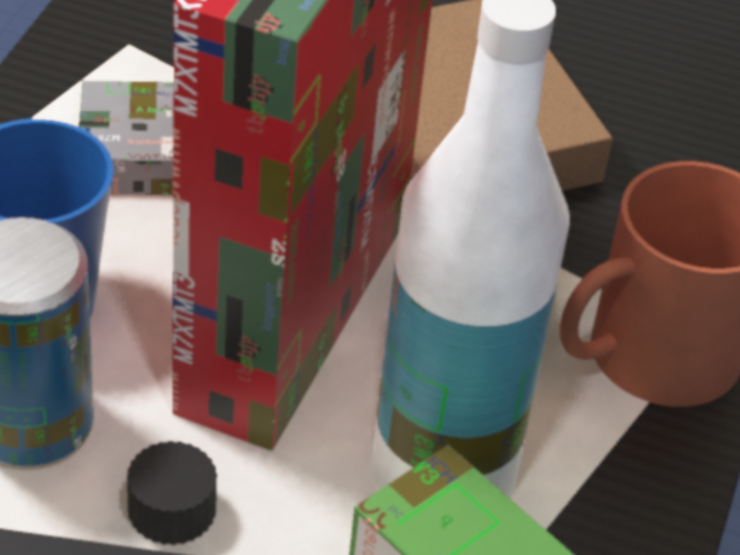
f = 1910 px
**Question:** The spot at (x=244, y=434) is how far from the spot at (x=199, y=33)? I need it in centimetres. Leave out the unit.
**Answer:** 25.7

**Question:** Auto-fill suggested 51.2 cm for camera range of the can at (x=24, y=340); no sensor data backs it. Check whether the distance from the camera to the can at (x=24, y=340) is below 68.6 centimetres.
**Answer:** no

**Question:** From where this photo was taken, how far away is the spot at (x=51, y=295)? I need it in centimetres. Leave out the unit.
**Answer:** 90.1

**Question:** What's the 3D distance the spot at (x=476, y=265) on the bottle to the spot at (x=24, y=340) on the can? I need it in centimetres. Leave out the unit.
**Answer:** 22.4

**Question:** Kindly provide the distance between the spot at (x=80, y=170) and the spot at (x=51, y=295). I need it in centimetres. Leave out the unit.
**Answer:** 14.6

